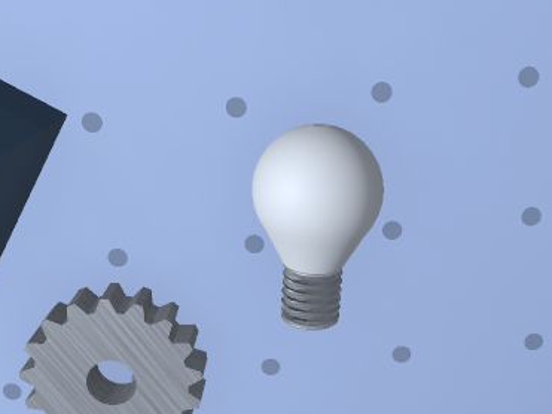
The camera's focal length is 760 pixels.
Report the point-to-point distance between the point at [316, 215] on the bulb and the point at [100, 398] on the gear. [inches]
2.7
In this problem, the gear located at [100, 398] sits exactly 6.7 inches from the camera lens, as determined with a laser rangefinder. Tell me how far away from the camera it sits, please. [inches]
6.7
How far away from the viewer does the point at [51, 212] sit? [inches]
6.5
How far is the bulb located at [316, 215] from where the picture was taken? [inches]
5.4
